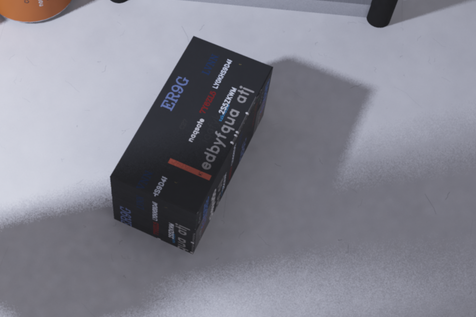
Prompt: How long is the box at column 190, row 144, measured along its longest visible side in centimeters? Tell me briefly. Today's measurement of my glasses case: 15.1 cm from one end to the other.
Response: The overall length of the box at column 190, row 144 works out to 14.3 cm.

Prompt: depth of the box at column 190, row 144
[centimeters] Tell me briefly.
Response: Measured from the camera, the box at column 190, row 144 is 55.2 cm away.

